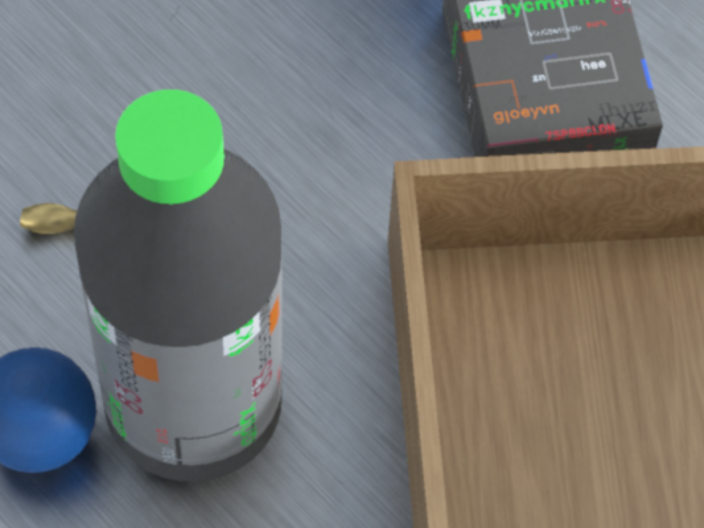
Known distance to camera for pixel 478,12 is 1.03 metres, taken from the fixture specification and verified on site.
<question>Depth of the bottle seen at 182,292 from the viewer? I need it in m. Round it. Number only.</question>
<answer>0.81</answer>
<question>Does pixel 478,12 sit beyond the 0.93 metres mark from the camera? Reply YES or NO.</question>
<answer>YES.</answer>
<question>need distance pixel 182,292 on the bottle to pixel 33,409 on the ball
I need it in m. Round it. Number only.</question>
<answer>0.14</answer>
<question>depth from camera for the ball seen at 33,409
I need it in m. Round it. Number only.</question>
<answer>0.91</answer>
